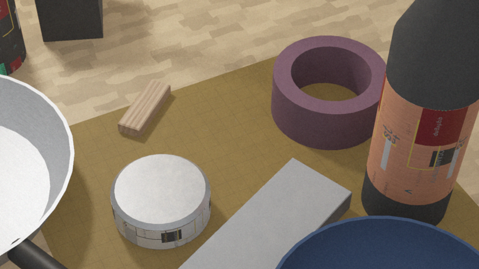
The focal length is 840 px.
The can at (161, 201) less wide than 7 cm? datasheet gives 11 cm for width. no
